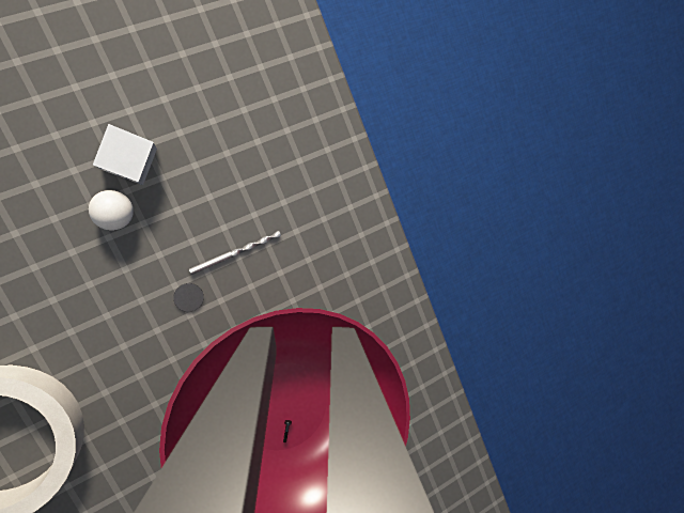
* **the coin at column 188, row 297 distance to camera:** 32.9 cm
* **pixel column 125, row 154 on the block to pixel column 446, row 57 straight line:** 100.3 cm
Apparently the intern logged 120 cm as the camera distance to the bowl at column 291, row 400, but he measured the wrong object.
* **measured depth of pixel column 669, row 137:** 135.5 cm
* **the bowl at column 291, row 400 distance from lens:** 35.8 cm
